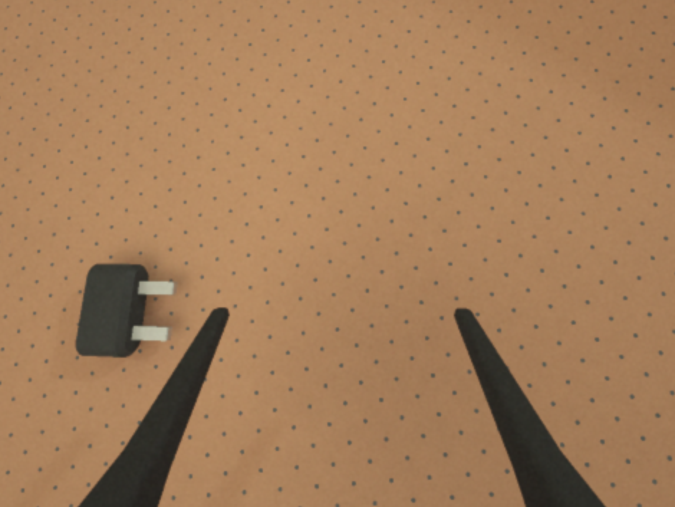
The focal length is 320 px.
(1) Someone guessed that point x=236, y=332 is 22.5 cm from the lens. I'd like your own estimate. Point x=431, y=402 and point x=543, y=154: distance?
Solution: 13.7 cm
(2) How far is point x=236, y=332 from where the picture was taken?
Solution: 16.3 cm
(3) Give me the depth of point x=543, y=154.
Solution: 16.4 cm
